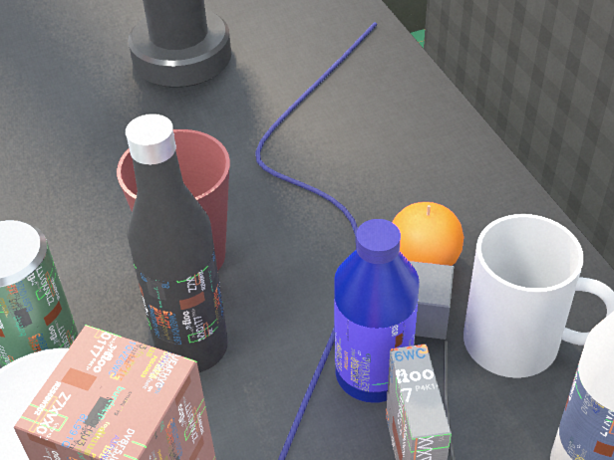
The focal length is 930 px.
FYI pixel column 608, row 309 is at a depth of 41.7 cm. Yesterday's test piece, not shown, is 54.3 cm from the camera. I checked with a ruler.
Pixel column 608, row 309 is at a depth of 41.7 cm.
